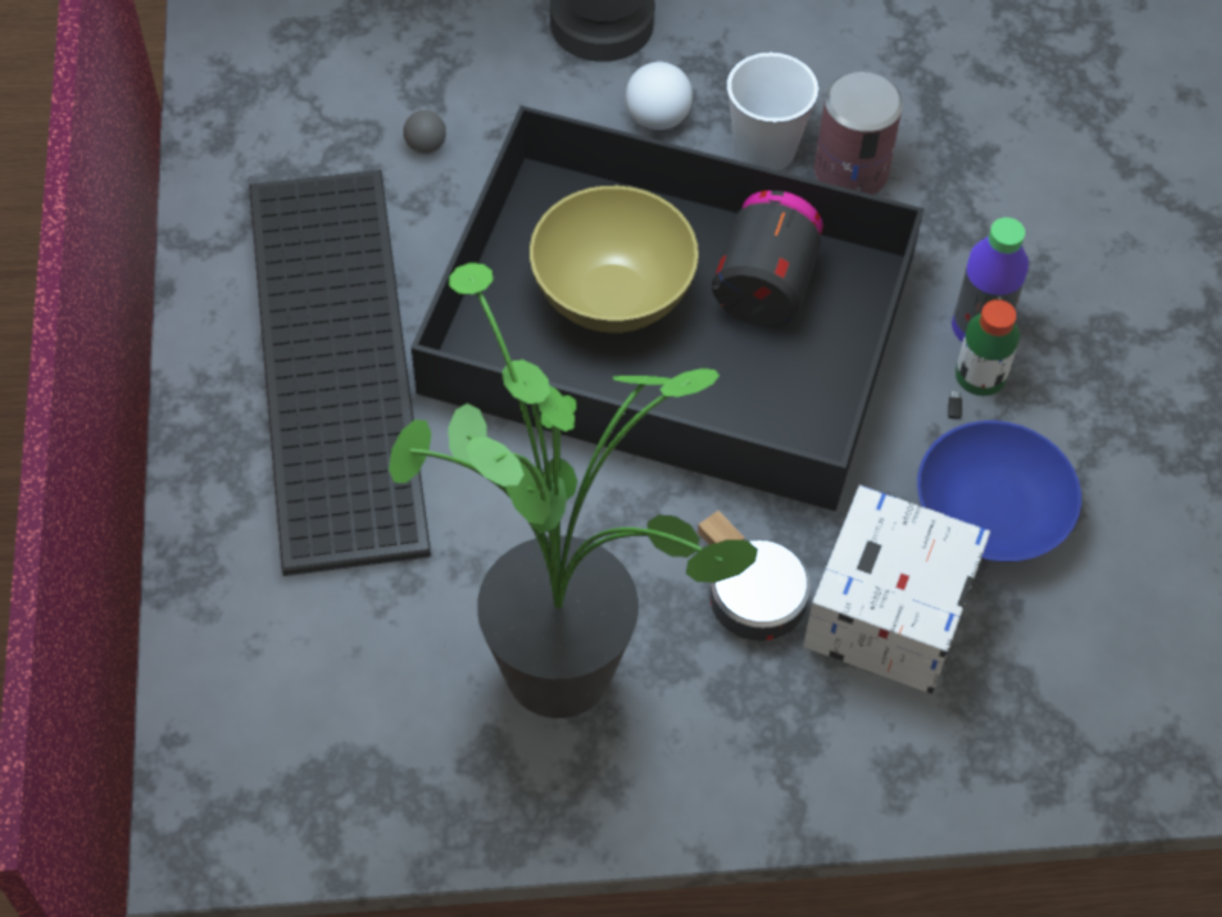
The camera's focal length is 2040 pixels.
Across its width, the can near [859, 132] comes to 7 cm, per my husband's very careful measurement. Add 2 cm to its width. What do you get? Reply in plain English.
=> That comes to 9 cm.
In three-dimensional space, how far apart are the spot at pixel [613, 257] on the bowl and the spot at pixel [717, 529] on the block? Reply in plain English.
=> The straight-line distance between the spot at pixel [613, 257] on the bowl and the spot at pixel [717, 529] on the block is 31 cm.
